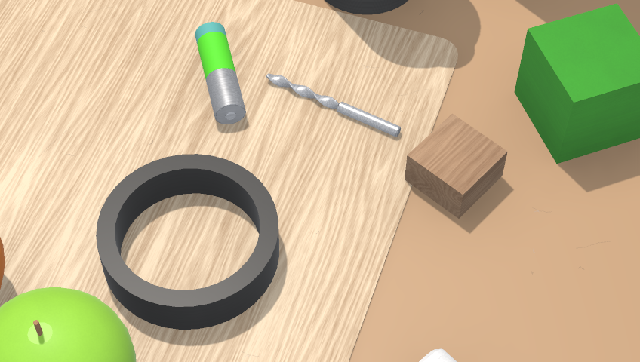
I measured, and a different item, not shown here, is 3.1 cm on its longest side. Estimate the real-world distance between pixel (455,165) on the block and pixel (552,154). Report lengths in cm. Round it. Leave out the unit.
7
